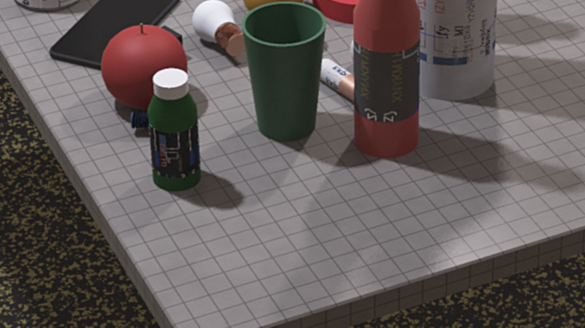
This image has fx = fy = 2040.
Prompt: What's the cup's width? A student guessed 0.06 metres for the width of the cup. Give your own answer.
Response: Around 0.07 metres across.

